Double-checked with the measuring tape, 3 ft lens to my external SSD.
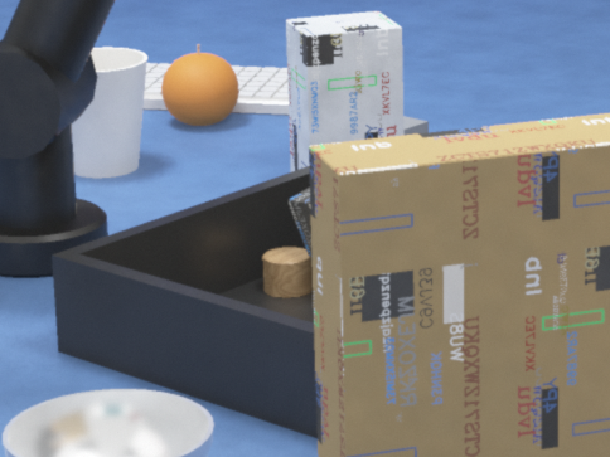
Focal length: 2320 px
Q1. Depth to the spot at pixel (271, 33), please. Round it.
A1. 9 ft.

